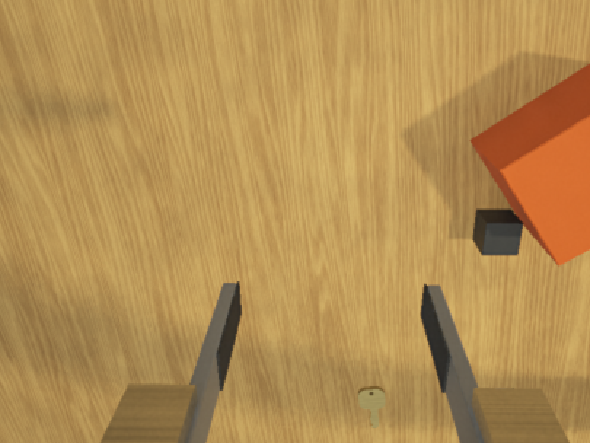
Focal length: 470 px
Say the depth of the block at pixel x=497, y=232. 323 mm
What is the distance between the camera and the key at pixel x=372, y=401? 426 mm
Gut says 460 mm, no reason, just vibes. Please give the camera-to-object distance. 426 mm
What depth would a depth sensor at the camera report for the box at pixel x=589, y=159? 256 mm
